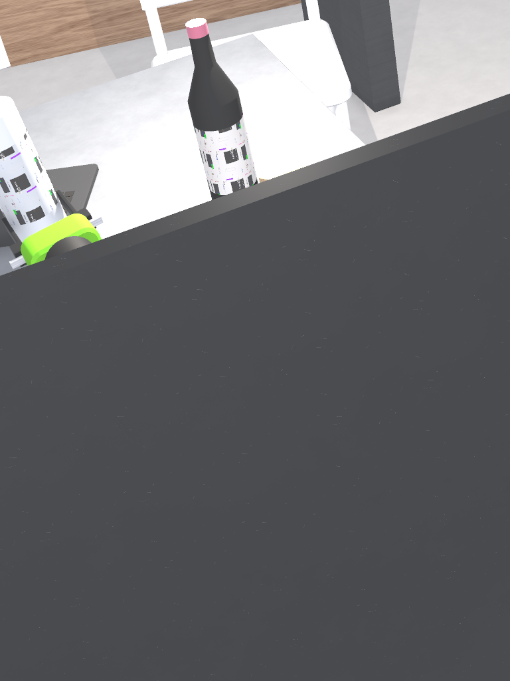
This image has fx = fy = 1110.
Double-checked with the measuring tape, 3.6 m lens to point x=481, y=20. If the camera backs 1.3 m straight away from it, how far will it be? 4.9 m
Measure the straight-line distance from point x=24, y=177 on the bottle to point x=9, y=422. approximately 0.746 m
